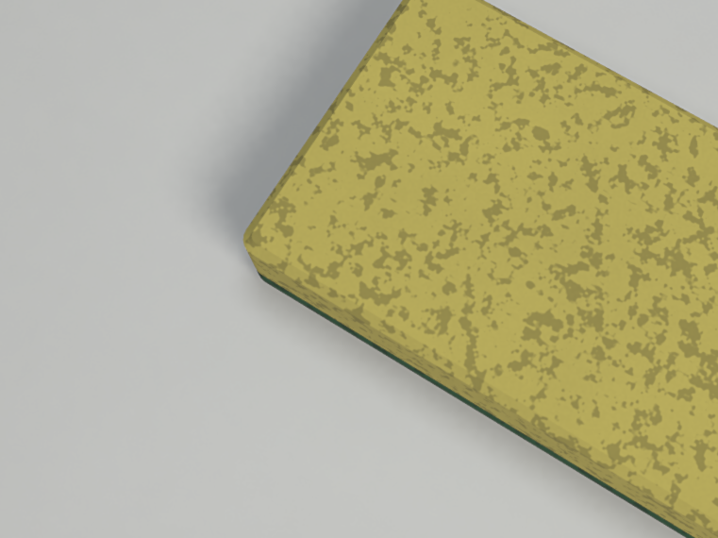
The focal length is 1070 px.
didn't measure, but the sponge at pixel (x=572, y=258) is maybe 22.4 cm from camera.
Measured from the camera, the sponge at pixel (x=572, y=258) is 21.4 cm away.
